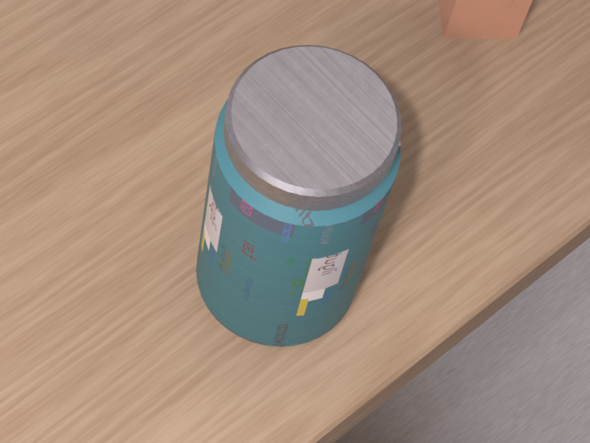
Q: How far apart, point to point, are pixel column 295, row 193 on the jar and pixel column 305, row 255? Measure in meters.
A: Around 0.044 metres
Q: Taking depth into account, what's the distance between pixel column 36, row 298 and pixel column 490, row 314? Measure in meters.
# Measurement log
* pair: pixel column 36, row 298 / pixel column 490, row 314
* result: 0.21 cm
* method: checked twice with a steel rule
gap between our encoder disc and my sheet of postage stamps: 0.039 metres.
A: That 0.21 cm doesn't fit this picture. I'd estimate 0.213 metres.
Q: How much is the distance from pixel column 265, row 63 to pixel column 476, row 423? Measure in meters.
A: Around 0.989 metres
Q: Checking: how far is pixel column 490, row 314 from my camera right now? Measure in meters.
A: Around 0.754 metres
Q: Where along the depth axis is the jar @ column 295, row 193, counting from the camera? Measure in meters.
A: Around 0.587 metres
